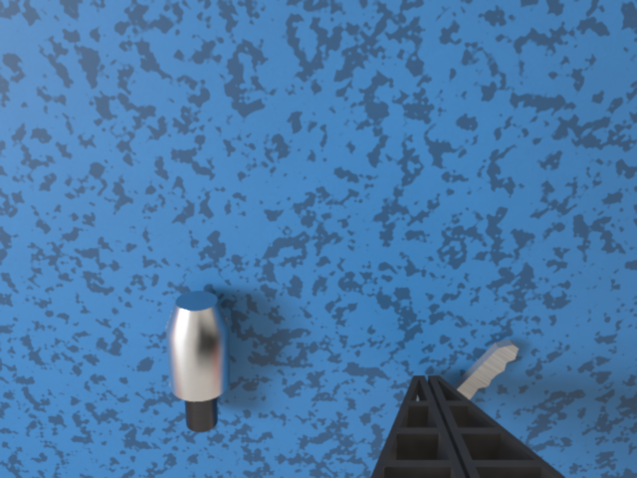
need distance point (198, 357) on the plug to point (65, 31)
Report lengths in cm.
7.7 centimeters.

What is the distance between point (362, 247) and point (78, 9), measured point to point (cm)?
8.1 centimeters.

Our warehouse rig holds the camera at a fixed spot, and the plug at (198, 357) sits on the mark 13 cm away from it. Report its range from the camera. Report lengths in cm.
13 centimeters.

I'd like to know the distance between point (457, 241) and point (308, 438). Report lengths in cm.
7.3 centimeters.

